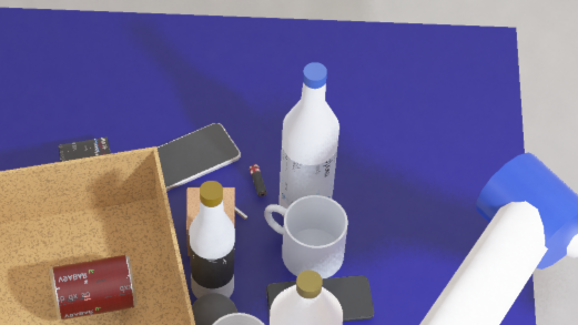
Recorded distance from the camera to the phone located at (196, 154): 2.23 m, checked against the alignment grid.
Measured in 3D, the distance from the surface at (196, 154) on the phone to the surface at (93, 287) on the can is 0.31 m.
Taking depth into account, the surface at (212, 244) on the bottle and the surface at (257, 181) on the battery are 0.25 m apart.
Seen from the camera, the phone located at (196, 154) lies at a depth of 2.23 m.
